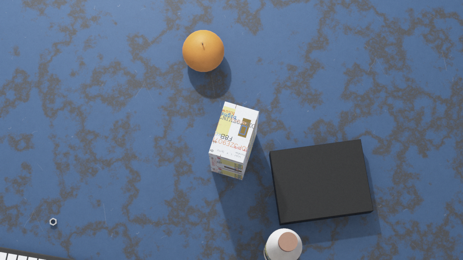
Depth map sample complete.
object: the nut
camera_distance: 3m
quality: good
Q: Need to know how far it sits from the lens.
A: 3m
